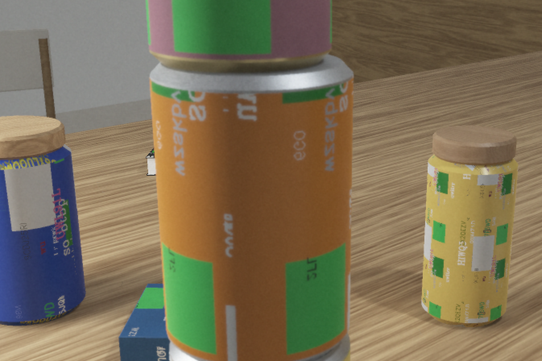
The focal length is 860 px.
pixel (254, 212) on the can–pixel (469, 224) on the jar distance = 30 centimetres.
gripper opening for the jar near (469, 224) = 6 centimetres.
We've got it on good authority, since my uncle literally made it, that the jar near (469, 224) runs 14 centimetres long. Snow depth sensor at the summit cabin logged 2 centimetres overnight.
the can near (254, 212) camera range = 30 centimetres.
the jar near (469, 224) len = 14 centimetres.
